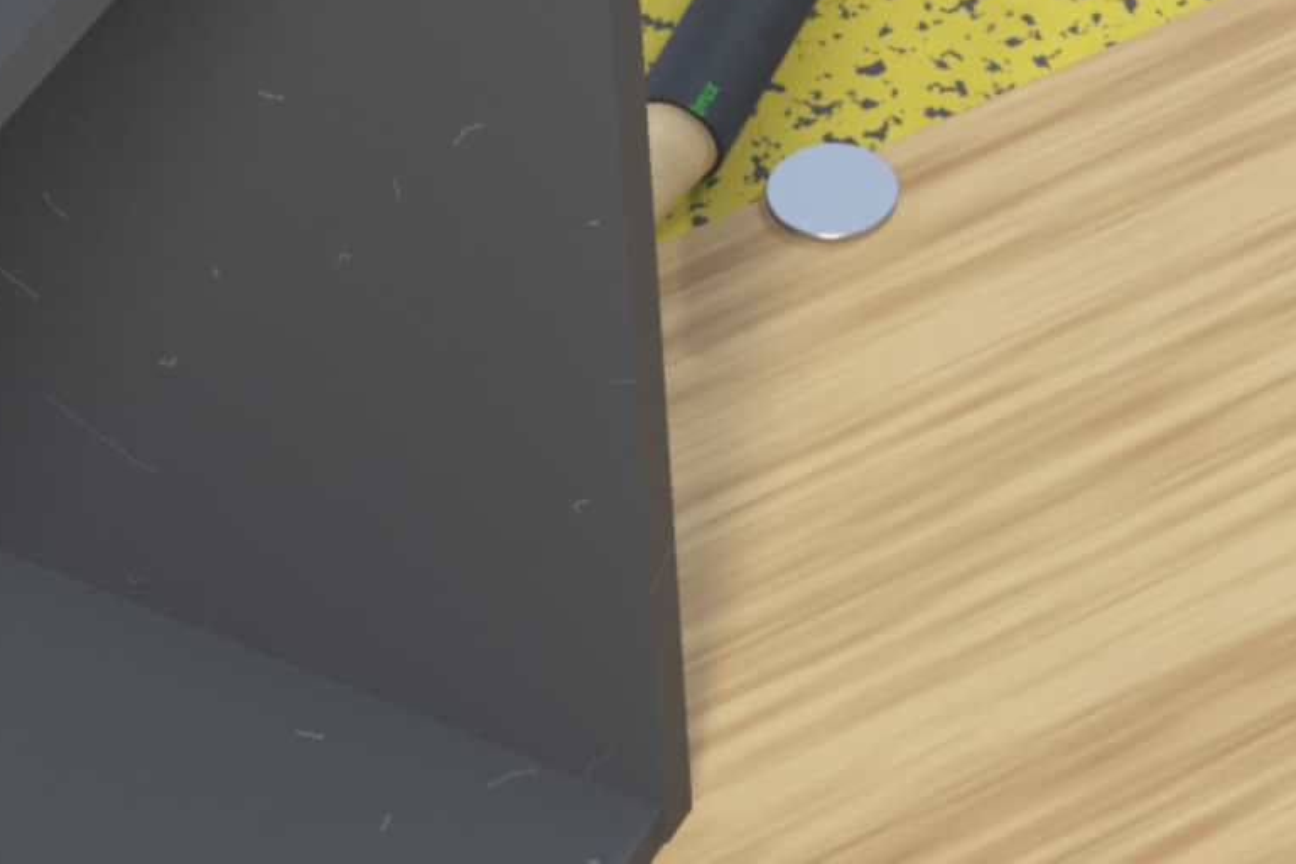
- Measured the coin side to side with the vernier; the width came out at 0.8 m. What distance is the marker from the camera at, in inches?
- 38.1 inches
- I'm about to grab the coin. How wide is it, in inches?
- Roughly 0.8 inches. The 0.8 m figure must have the wrong number or unit.
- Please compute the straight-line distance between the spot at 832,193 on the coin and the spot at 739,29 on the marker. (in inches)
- 1.2 inches
